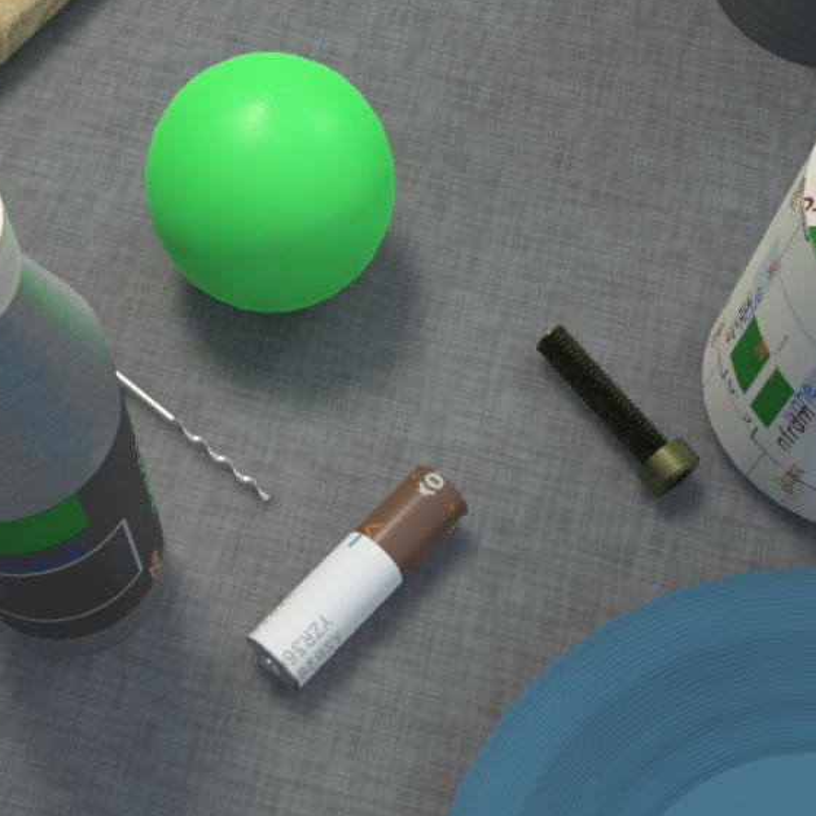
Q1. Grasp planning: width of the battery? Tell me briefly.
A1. 1.8 centimeters wide.

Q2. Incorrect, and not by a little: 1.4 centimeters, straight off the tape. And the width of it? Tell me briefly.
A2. Using the given value, 1.4 centimeters.

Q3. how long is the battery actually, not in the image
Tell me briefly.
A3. 5.3 centimeters end to end.

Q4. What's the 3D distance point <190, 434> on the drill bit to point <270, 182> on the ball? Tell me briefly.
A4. It comes to 5.8 centimeters.

